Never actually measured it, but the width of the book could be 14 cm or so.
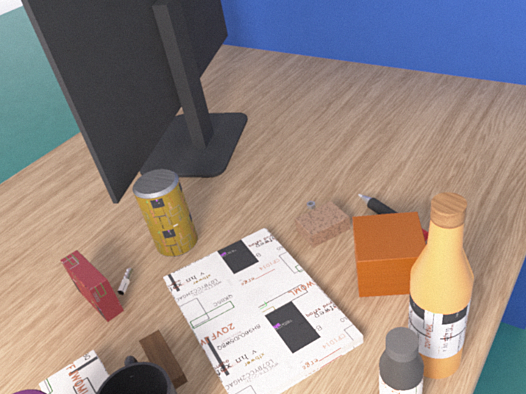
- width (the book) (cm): 16.7
